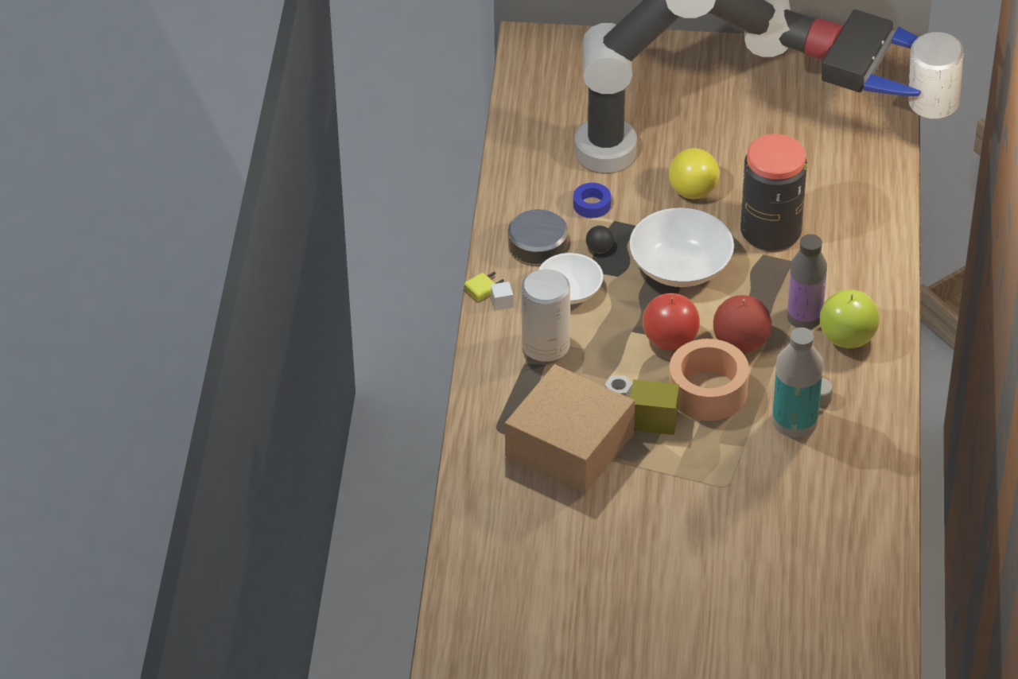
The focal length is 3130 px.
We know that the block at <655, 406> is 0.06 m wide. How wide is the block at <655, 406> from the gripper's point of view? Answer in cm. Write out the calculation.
Actual size = 6.0 cm (your figure)
No estimate is needed, so the answer is 6.0 cm.
